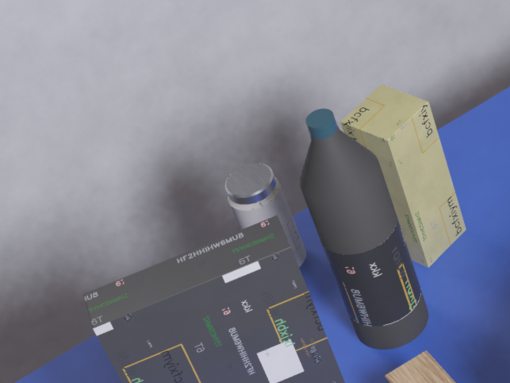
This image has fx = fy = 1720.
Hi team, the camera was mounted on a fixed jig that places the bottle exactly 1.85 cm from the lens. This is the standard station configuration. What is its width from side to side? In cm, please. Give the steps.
1.85 cm can't be right, so I'll go by the picture.
Depth ≈ 185.3 cm
Edge pixels: (320, 240), (396, 215)
Size in the image = √((396 − 320)² + (240 − 215)²) = 80 px
Real size = depth × size in the image ÷ focal length = 185.3 × 80 ÷ 1720 = 8.6 cm
